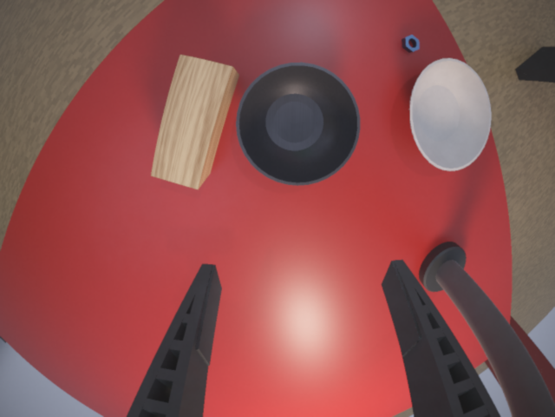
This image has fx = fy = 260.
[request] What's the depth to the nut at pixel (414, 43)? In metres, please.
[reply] 0.233 m
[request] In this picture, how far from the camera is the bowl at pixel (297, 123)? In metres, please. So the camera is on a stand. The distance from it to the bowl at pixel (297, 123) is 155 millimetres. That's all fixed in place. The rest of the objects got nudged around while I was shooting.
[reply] 0.155 m
